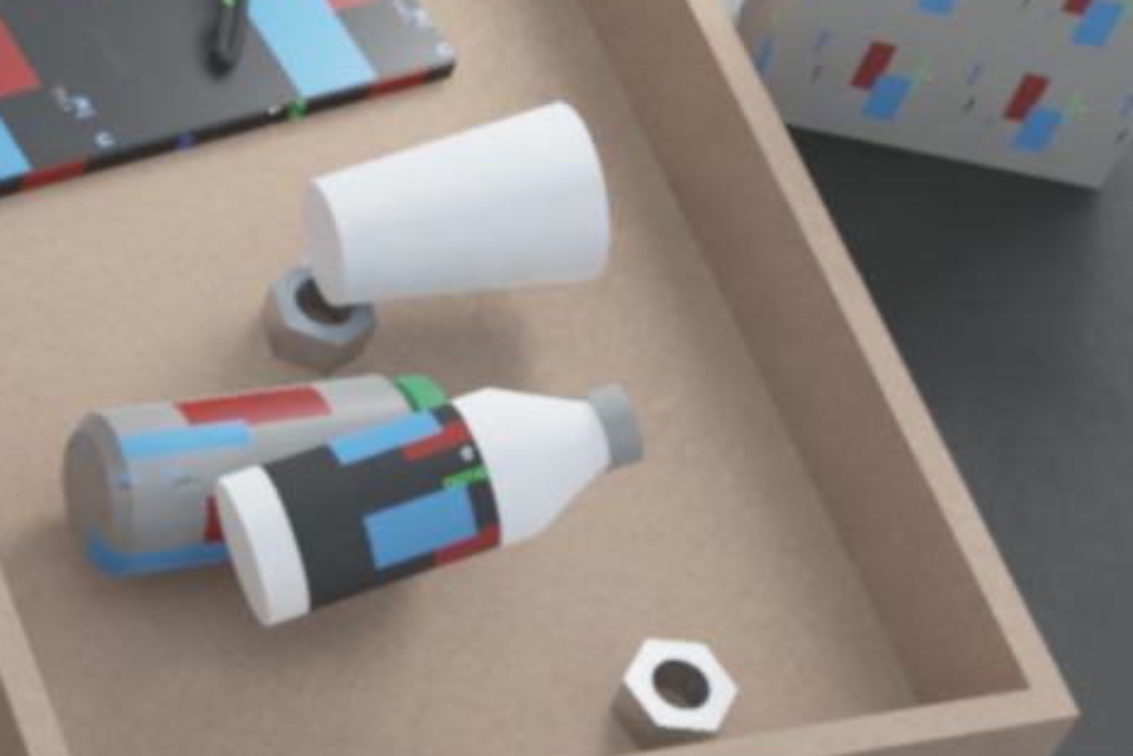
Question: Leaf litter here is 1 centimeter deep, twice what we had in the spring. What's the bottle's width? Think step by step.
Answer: Depth: about 177.1 cm
Edges: (410, 415), (458, 561)
Size in the image = sqrt((458 - 410)^2 + (561 - 415)^2) = 154 px
Focal length: about 4890 px
Actual size = depth * size in the image / focal length = 177.1 * 154 / 4890 = 5.6 cm
